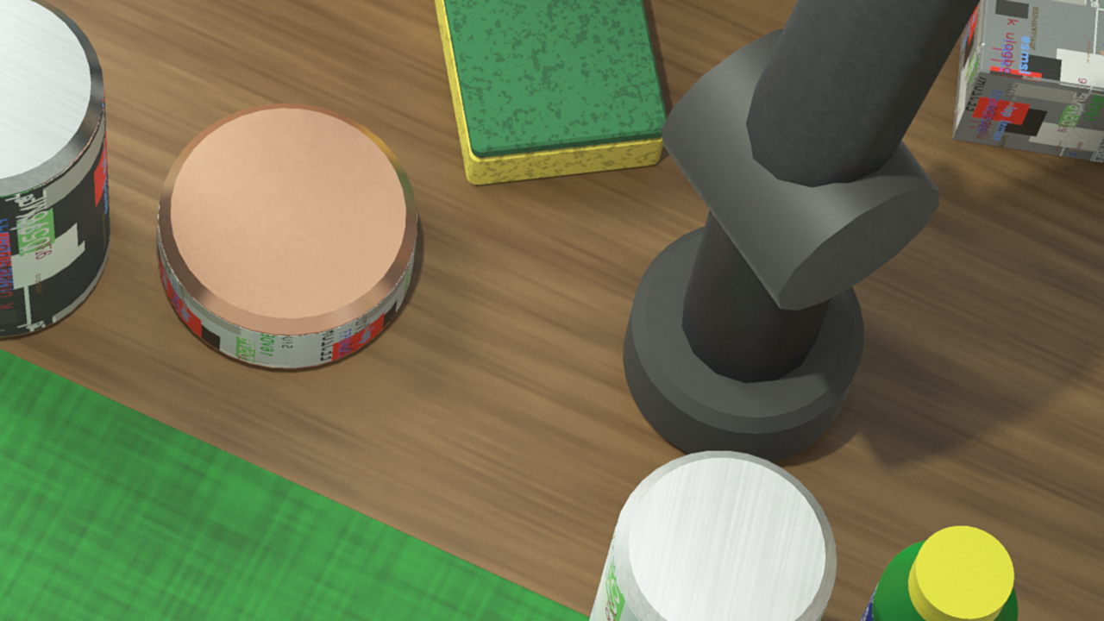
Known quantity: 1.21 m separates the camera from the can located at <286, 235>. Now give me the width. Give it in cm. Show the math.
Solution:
Depth = 121.0 cm (your figure)
Edges: (158, 236), (416, 236)
Size in pixels = 416 − 158 = 258 px
Focal length ≈ 3710 px
Actual size = depth × size in pixels / focal length = 121.0 × 258 / 3710 = 8.4 cm
